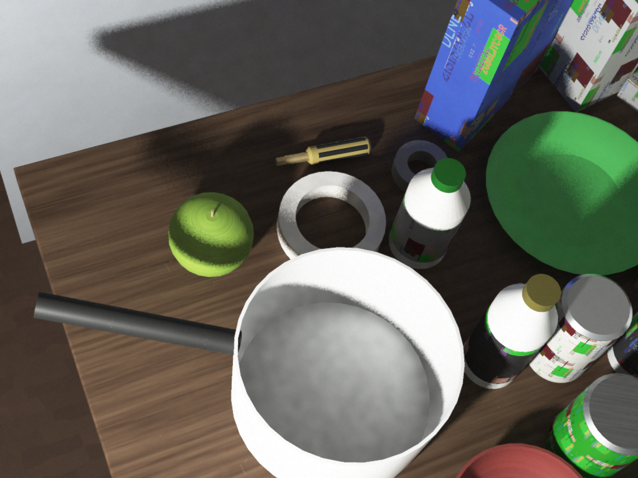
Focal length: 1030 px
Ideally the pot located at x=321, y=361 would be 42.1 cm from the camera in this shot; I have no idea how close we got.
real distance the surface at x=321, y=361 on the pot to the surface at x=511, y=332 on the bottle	19.5 cm.
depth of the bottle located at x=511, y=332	89.8 cm.
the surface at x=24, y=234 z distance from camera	175.2 cm.
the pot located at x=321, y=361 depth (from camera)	99.3 cm.
